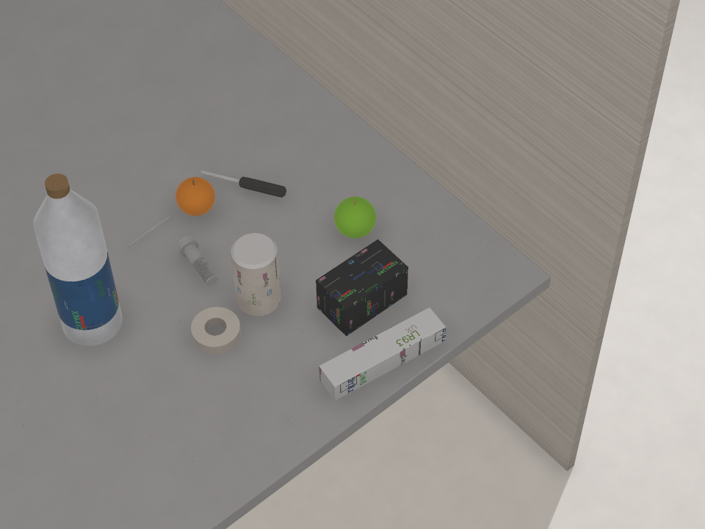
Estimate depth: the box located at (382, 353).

6.7 feet

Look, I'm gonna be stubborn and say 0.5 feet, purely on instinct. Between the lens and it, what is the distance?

6.7 feet

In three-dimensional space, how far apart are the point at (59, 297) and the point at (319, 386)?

1.3 feet

